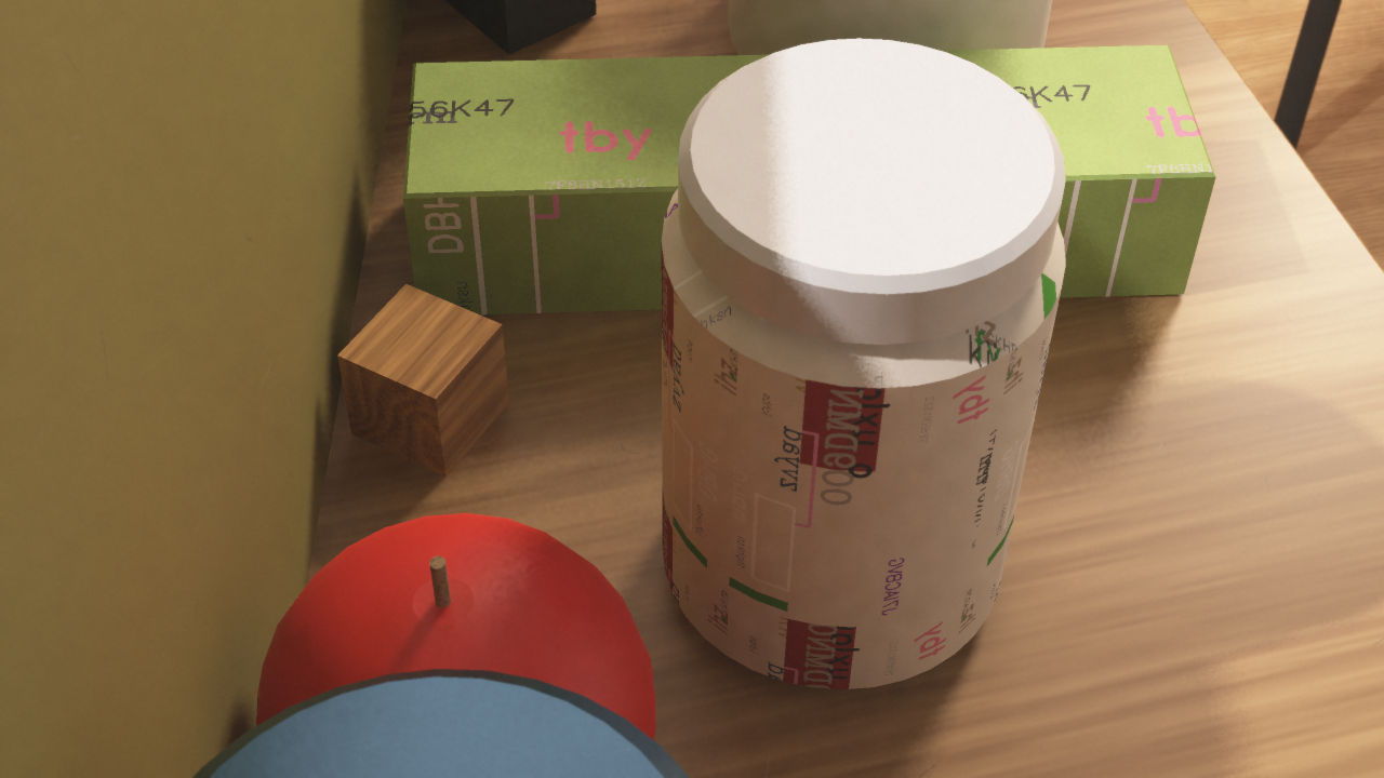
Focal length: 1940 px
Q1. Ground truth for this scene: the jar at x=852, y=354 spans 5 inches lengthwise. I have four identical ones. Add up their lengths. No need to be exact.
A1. 20 inches

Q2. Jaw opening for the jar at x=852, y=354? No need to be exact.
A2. Approximately 3 inches

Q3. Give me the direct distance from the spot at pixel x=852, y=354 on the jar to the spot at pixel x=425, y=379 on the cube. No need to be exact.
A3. Approximately 5 inches

